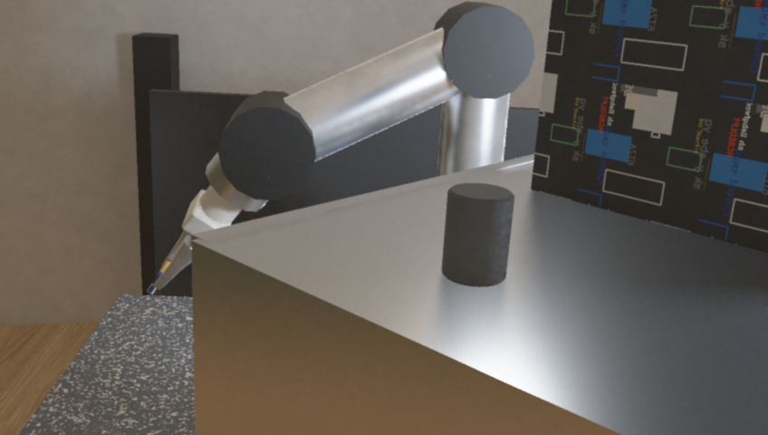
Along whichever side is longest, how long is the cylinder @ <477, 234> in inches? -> ~1.6 inches
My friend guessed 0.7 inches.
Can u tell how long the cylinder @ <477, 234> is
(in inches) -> ~1.6 inches
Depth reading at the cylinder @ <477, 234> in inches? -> ~11.8 inches
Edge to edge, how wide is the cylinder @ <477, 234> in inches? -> ~1 inch
